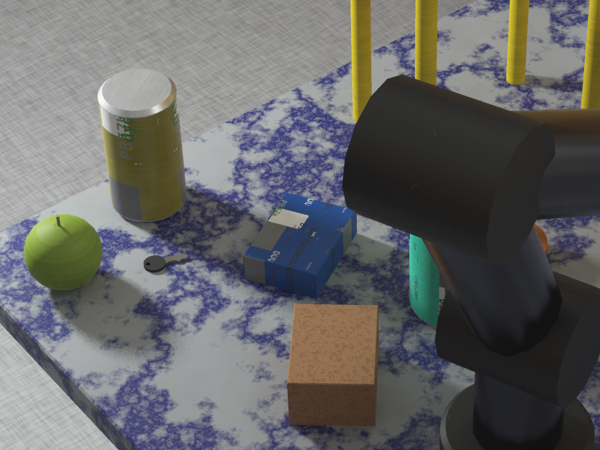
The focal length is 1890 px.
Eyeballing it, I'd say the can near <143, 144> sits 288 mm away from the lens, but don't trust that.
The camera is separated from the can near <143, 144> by 1580 mm.
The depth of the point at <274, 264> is 1556 mm.
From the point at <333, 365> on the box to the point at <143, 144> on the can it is 273 mm.
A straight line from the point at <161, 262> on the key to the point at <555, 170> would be 556 mm long.
